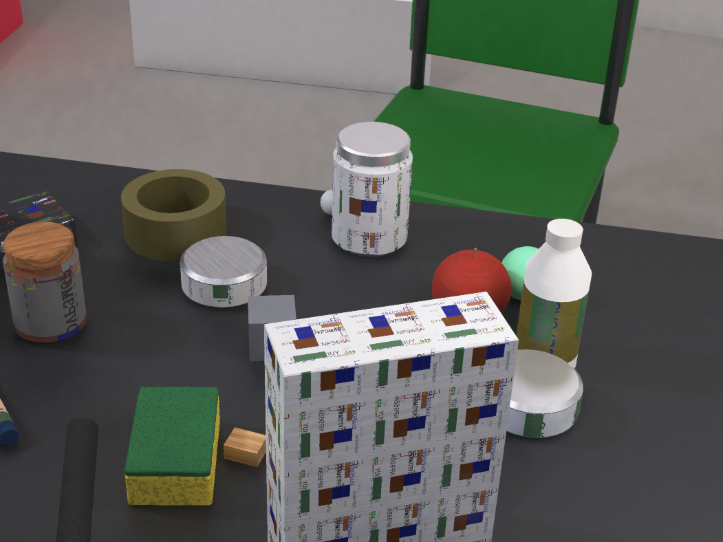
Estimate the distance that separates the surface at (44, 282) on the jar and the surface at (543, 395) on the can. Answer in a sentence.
Measured in 3D, the distance from the surface at (44, 282) on the jar to the surface at (543, 395) on the can is 44.8 cm.

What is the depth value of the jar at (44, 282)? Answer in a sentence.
The distance between the lens and the jar at (44, 282) is 102.9 cm.

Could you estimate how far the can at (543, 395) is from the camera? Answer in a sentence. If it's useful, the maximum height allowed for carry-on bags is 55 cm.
The can at (543, 395) has a depth from the camera of 98.2 cm.

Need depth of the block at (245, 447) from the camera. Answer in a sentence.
The distance from the camera to the block at (245, 447) is 94.6 cm.

